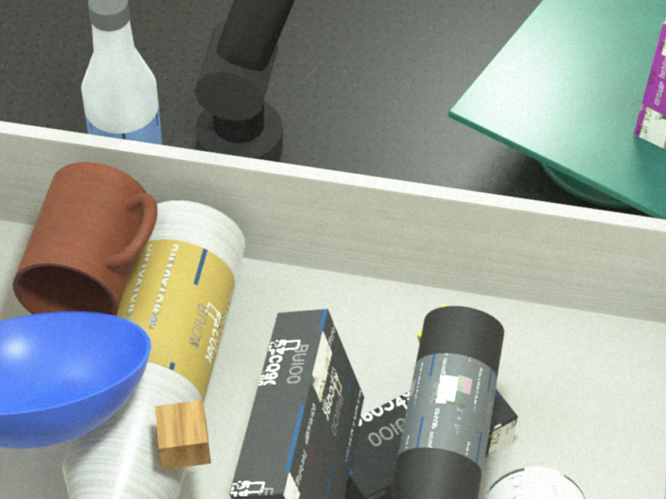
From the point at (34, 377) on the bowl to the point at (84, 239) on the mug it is 11 cm.
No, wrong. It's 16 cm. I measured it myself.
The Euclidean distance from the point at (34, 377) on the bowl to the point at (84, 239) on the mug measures 16 cm.
